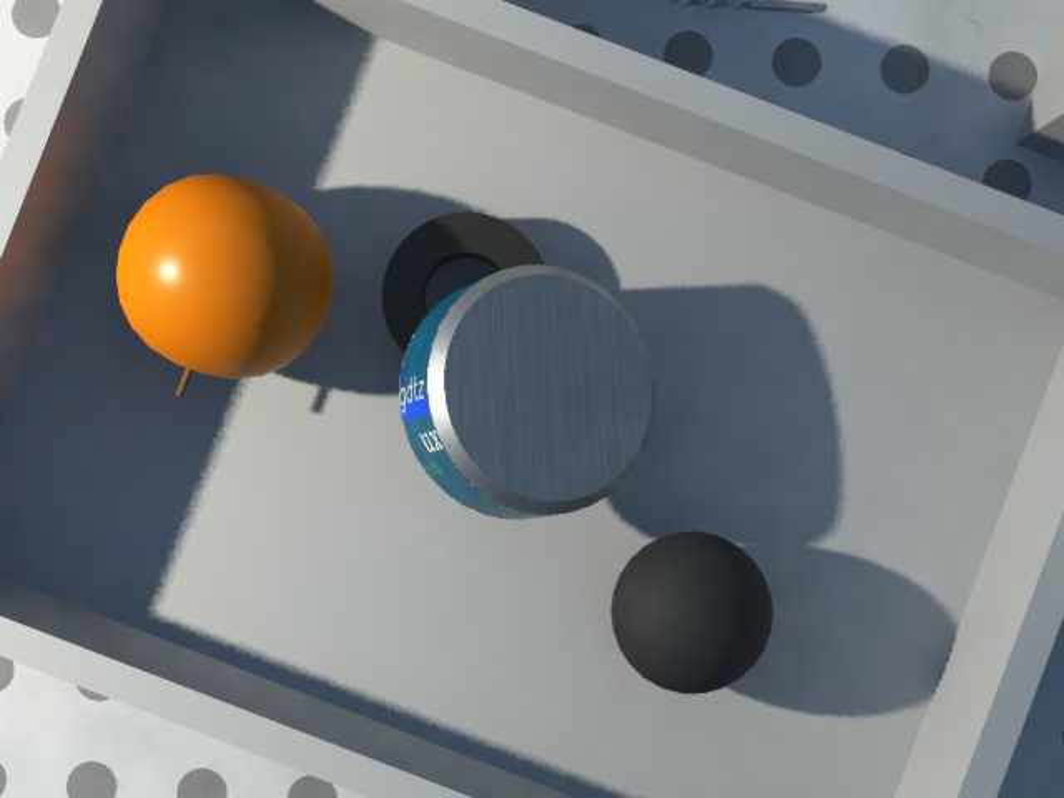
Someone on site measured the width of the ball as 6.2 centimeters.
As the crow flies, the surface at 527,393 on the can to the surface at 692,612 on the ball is 10.5 centimeters.
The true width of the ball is 6.2 centimeters.
